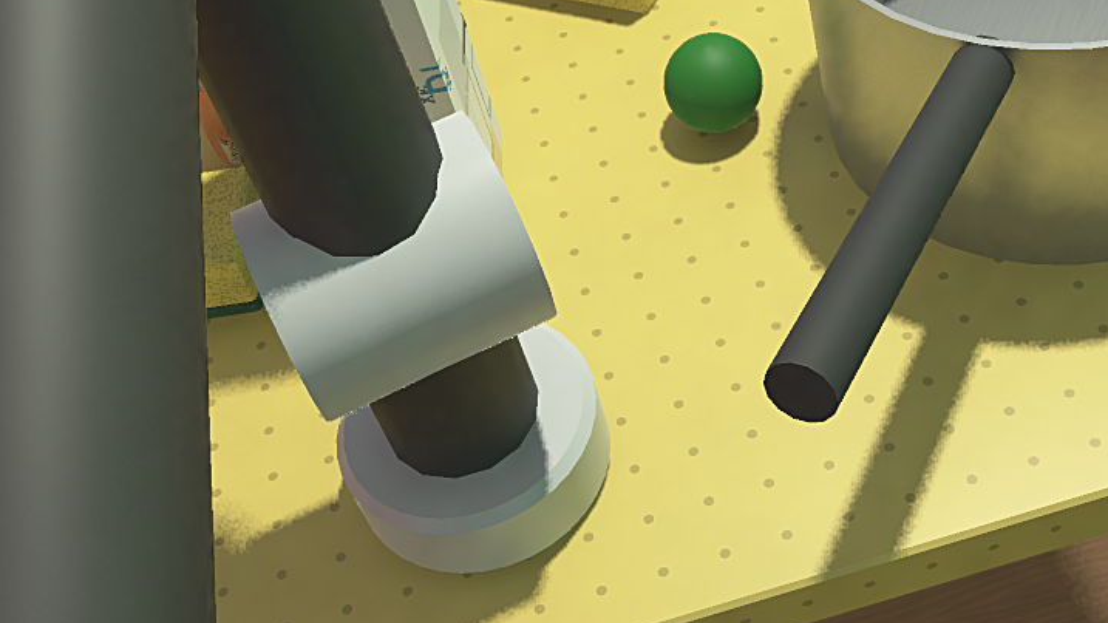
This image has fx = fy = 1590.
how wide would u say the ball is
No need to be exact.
Measured across, the ball comes to 4 cm.
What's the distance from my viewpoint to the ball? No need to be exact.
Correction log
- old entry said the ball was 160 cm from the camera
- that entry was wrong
The depth of the ball is 66 cm.
